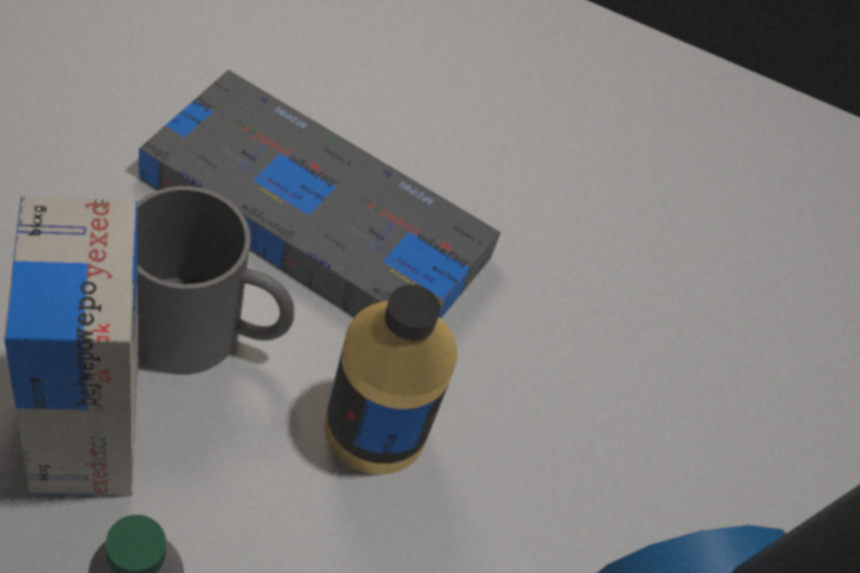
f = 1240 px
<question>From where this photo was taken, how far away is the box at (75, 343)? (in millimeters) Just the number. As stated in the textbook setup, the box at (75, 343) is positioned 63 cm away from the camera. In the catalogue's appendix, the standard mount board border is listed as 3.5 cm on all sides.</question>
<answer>630</answer>
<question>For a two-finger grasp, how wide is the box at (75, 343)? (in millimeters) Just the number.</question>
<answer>67</answer>
